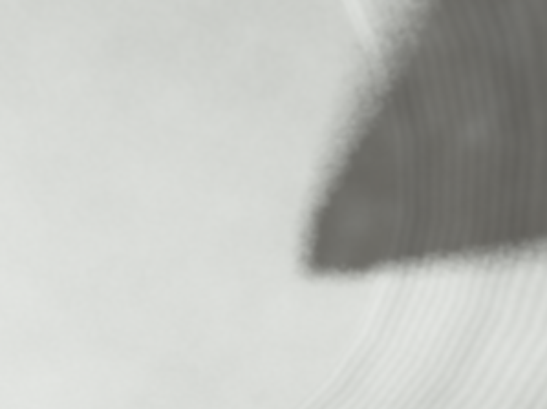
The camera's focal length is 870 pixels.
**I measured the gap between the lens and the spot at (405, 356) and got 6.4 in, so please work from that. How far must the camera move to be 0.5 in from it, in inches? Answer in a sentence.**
That comes to 5.9 in.

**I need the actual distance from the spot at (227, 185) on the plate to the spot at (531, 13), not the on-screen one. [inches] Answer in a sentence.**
It comes to 2.2 in.

